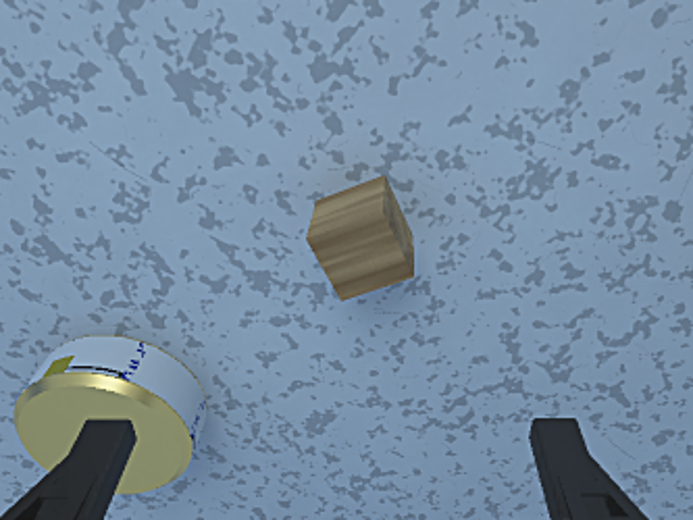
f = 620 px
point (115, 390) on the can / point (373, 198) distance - 15 centimeters.
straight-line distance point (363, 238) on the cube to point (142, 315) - 13 centimeters.
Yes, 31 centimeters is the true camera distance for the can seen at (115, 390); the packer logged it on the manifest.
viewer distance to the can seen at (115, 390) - 31 centimeters.
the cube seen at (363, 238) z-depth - 25 centimeters.
